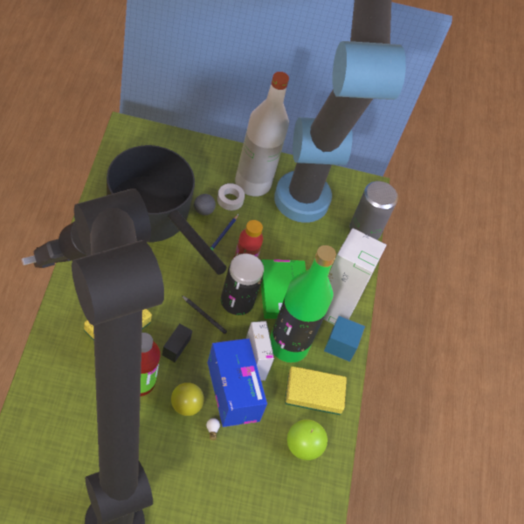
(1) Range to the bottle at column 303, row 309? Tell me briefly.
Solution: Its depth is about 5.1 ft.
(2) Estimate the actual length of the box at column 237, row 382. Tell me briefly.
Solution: 0.5 ft or so.
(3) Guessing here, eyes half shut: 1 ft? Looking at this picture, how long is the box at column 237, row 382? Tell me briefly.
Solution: close to 0.5 ft
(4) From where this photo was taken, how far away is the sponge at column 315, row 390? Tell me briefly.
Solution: That's 5.4 ft.
